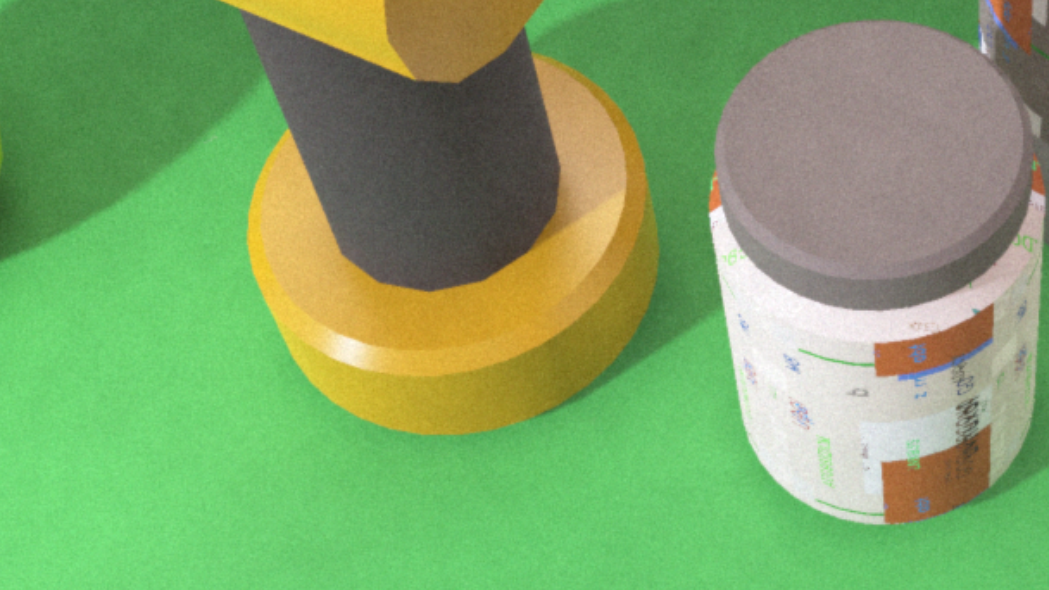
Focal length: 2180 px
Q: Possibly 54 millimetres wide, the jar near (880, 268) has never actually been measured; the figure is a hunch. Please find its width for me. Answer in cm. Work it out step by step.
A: Distance: about 42.4 cm
Endpoints: (718, 271), (1039, 271)
Span in pixels = 1039 - 718 = 321 px
Actual span = distance * span in pixels / focal length = 42.4 * 321 / 2180 = 6.2 cm
